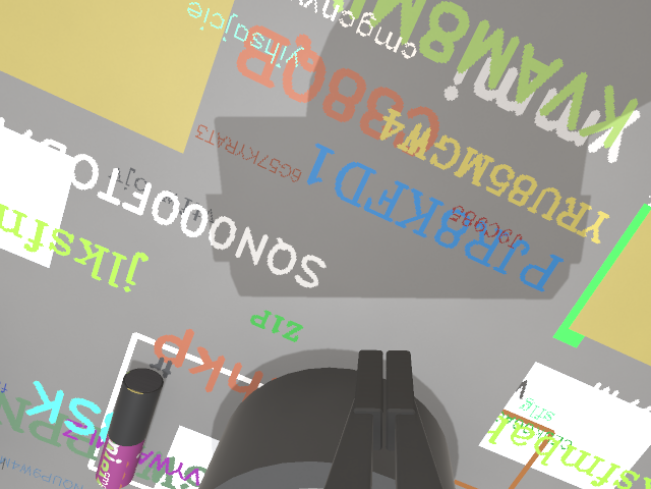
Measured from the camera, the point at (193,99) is 160 mm away.
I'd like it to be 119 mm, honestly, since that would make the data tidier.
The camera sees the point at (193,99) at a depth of 160 mm.
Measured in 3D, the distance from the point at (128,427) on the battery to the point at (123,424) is 2 mm.
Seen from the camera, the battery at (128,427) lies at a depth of 189 mm.
